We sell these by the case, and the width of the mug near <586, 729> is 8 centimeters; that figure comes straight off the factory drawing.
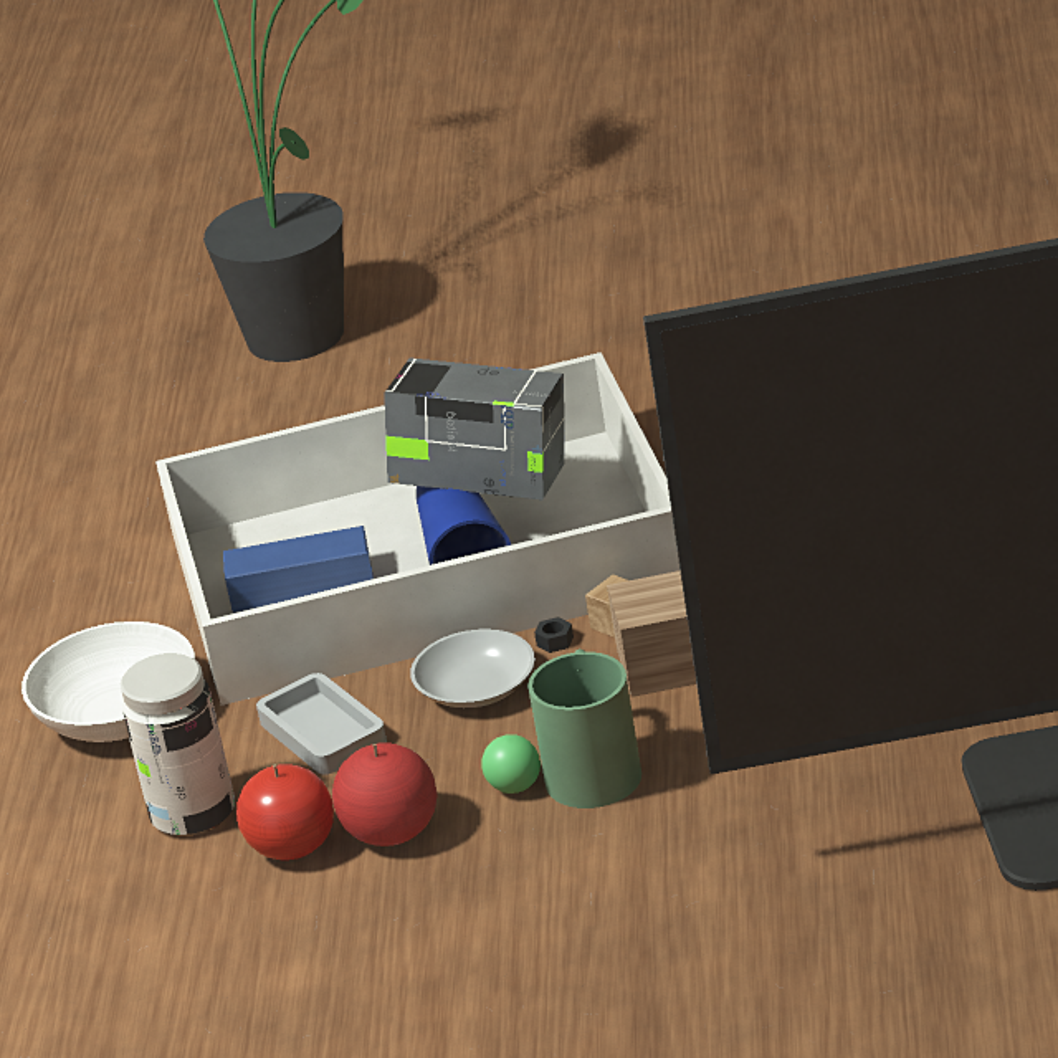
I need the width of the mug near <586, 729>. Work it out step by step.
Actual size ≈ 8.0 cm (your figure)
Answer: 8.0 cm
